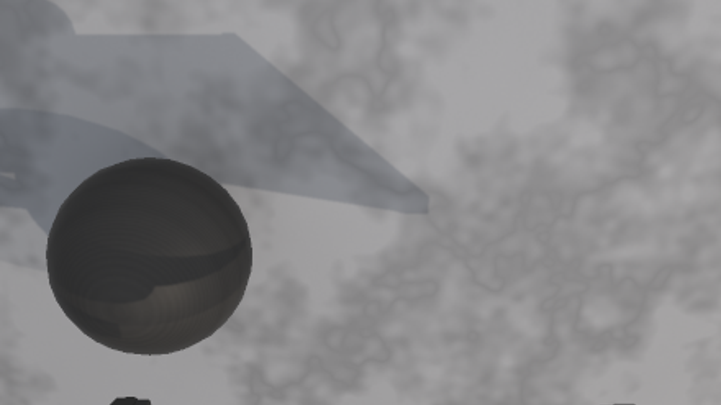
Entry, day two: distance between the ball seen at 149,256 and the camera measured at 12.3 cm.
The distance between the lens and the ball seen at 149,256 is 12.3 cm.
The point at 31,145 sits 15.6 cm from the camera.
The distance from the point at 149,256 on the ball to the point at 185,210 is 1.1 cm.
